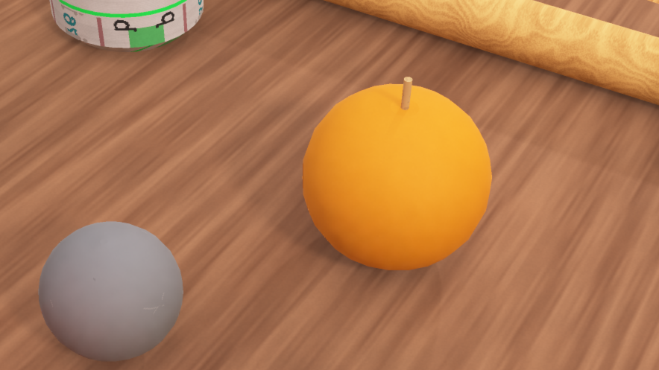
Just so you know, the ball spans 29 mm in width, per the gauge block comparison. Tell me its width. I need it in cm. 2.9 cm
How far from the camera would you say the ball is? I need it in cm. The camera is 20 cm from the ball.
